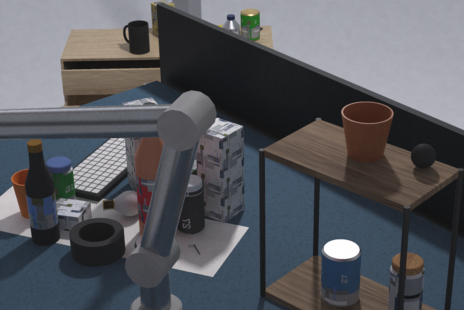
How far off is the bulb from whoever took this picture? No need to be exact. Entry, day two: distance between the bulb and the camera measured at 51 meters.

About 2.2 meters, going by the photo. Is 51 meters a typo?

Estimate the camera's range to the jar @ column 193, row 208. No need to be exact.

Approx. 2.2 meters

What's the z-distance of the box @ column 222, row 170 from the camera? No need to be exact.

Approx. 2.2 meters

